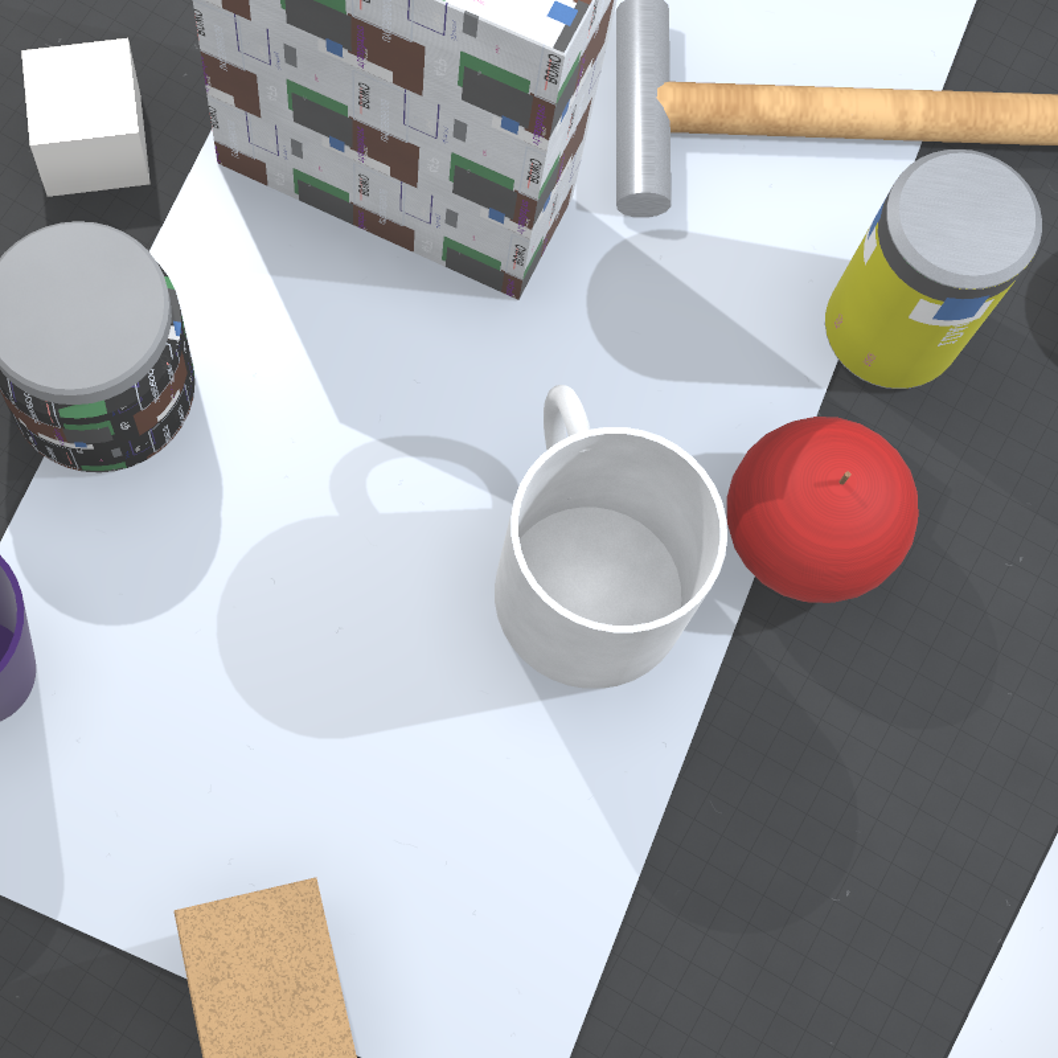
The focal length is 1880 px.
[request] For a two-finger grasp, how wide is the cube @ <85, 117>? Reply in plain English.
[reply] It's about 5.4 cm across.
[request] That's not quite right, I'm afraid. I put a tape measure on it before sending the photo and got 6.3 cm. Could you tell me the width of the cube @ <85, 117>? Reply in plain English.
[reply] 6.3 cm
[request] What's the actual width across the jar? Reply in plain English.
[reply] 10.3 cm
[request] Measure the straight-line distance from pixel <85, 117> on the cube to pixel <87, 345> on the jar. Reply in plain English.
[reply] 17.4 cm
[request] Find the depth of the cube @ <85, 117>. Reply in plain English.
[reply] That's 105.7 cm.
